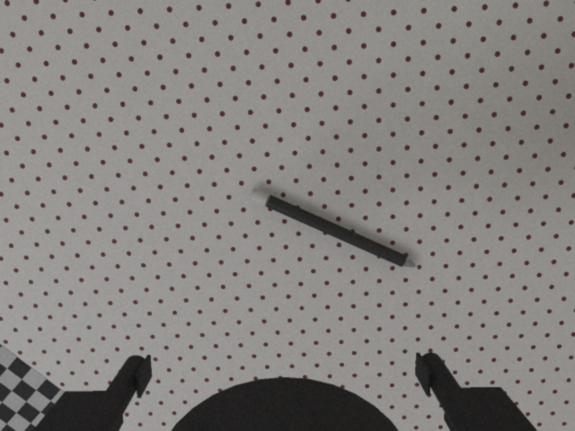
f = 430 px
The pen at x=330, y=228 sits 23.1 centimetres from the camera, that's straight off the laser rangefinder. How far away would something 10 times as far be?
Going by the figure you gave, it's 231 centimetres.
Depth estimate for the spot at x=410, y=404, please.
That's 26.1 centimetres.
